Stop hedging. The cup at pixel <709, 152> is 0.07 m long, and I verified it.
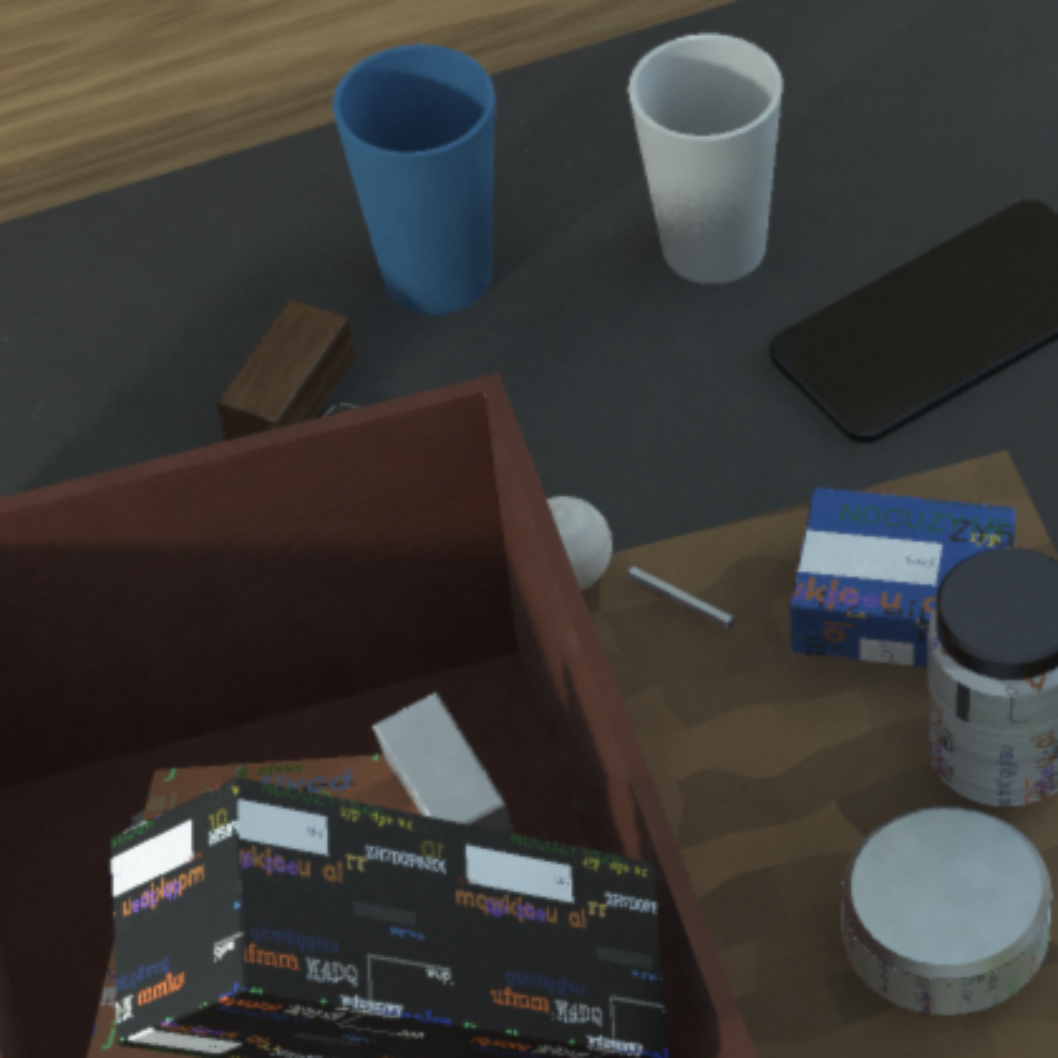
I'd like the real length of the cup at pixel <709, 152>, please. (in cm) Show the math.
Real span = 7.0 cm (as stated)
No estimate is needed, so the answer is 7.0 cm.
